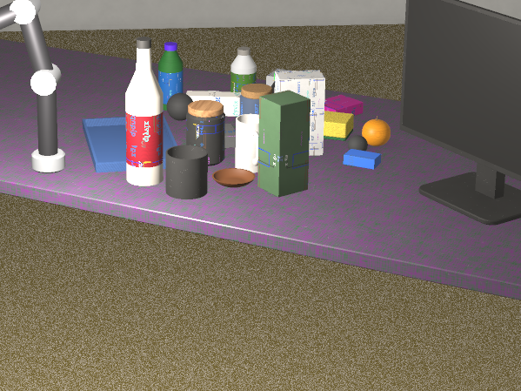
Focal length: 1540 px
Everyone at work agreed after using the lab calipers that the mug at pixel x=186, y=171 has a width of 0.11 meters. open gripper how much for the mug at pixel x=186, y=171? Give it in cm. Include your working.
Physical size: about 11.0 cm (given)
So the width is 11.0 cm.
